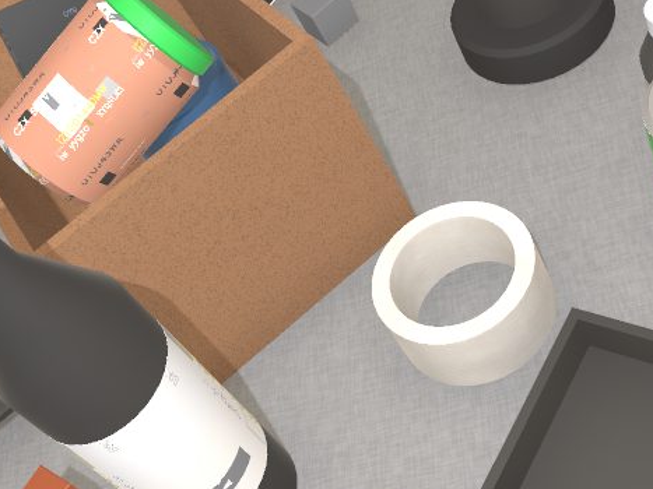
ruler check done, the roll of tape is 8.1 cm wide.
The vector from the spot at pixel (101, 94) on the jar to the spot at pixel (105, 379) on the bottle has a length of 19 cm.
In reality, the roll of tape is 8.1 cm wide.
